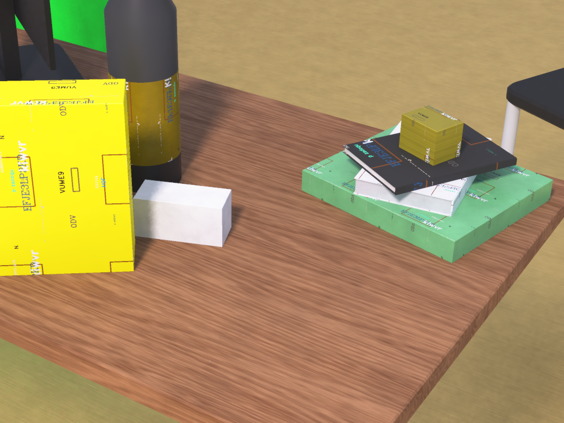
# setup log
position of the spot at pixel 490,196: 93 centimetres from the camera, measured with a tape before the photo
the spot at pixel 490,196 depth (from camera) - 93 centimetres
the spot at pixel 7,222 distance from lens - 81.8 centimetres
